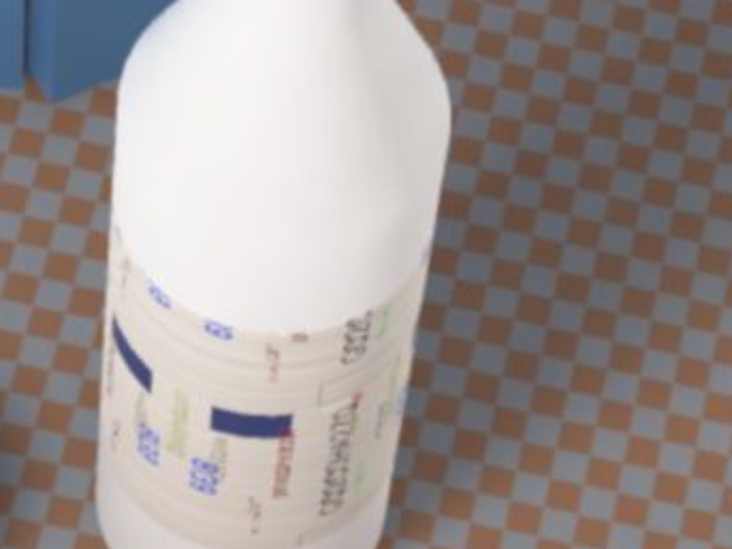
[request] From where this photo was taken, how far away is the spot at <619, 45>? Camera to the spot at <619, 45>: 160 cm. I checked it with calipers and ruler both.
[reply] 160 cm
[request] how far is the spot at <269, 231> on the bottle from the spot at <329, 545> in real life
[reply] 19.5 cm
